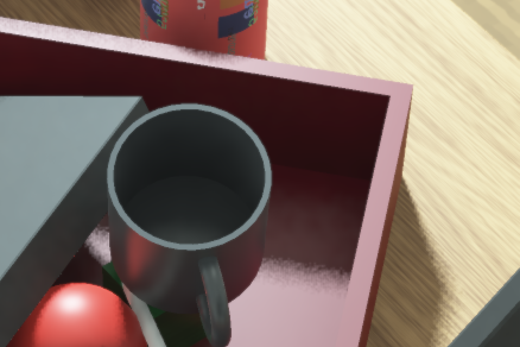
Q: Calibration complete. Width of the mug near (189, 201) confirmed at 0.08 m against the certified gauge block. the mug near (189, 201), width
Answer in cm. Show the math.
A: Actual size ≈ 8.0 cm (given)
There's nothing to calculate: the width is 8.0 cm.
